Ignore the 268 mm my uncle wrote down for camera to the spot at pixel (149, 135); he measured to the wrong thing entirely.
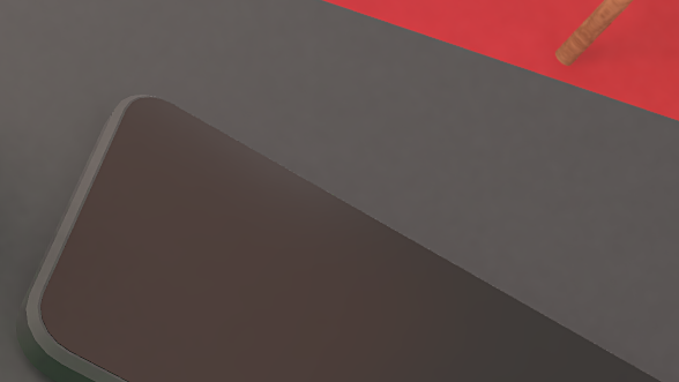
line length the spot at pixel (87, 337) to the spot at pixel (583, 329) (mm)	133
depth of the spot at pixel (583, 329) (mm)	344
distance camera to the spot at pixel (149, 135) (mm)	294
